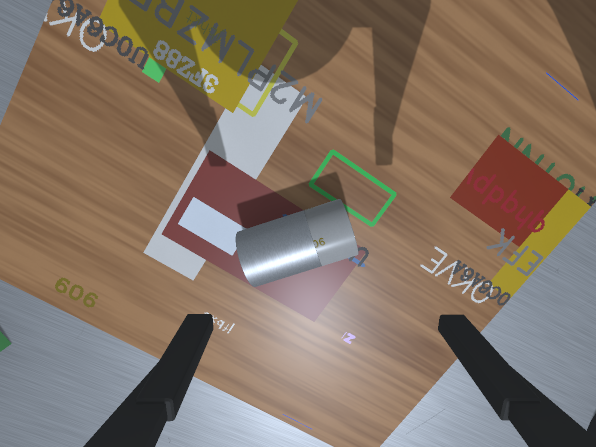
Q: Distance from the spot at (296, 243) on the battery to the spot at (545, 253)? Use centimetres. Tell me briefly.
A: I'd say 16.4 cm.
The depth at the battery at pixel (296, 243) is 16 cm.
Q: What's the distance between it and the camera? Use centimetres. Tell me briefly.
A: The depth is 16 cm.
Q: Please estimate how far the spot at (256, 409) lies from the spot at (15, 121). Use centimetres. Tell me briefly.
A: It comes to 22.8 cm.
